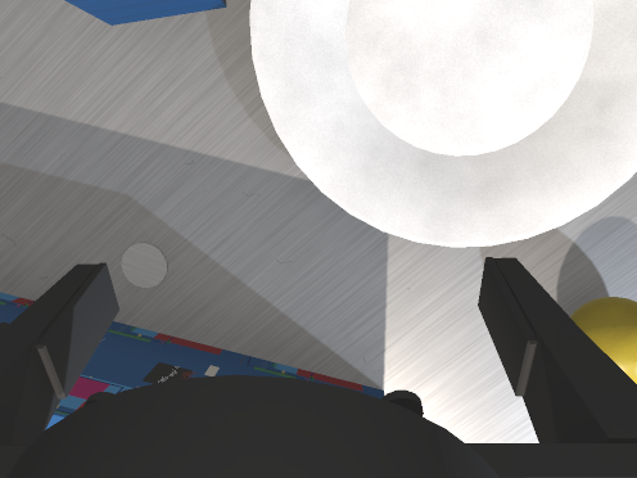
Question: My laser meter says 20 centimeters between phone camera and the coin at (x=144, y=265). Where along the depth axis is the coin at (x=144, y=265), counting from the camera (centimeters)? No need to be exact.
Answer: 20 centimeters

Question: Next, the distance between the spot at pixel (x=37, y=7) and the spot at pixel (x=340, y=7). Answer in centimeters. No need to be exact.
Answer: approximately 11 centimeters

